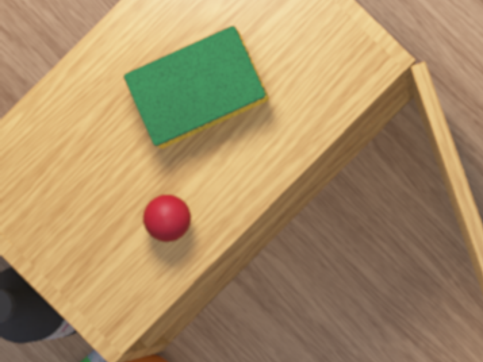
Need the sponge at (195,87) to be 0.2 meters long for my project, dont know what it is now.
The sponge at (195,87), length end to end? 0.11 meters
